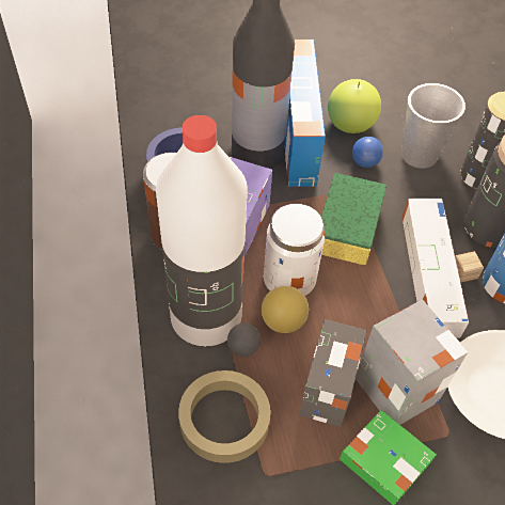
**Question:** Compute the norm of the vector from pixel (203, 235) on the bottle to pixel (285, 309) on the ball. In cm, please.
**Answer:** 18.7

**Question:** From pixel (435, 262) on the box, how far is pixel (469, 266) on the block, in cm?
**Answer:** 4.8

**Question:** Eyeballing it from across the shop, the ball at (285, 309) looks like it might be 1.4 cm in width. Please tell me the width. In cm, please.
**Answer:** 5.4

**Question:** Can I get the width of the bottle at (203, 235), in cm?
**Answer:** 8.3

